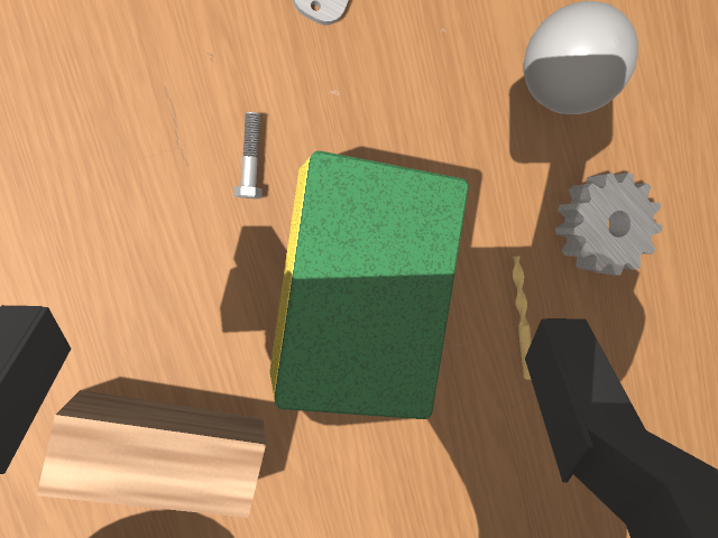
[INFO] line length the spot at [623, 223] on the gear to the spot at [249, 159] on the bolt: 17 cm
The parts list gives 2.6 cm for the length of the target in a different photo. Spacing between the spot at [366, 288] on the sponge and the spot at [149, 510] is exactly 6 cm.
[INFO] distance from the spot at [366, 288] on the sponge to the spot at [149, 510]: 6 cm
